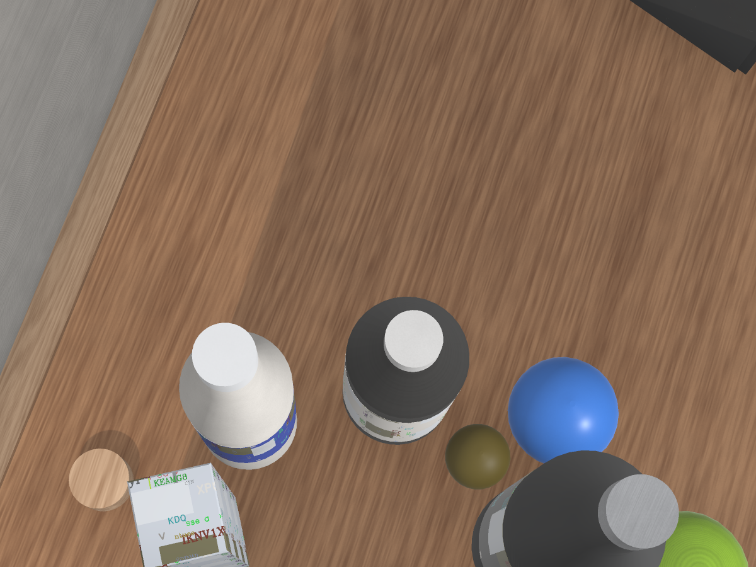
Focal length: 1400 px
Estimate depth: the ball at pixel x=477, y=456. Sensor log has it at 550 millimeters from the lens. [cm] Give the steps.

Depth ≈ 55.0 cm (your figure)
No estimate is needed, so the answer is 55.0 cm.
